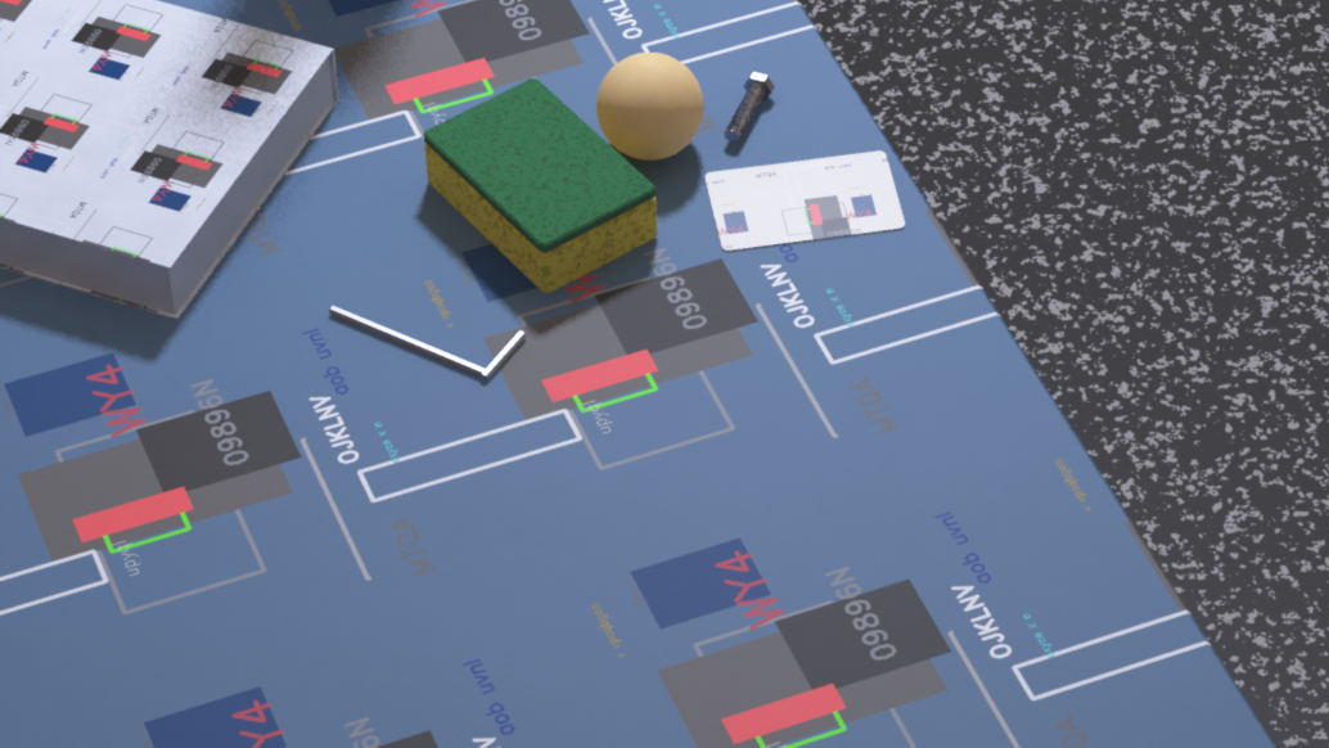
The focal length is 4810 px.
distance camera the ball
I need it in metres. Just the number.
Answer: 2.22
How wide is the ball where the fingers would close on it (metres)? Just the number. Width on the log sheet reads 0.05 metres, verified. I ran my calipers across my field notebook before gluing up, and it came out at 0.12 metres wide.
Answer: 0.05
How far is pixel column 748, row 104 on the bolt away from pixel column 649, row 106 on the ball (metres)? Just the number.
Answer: 0.07
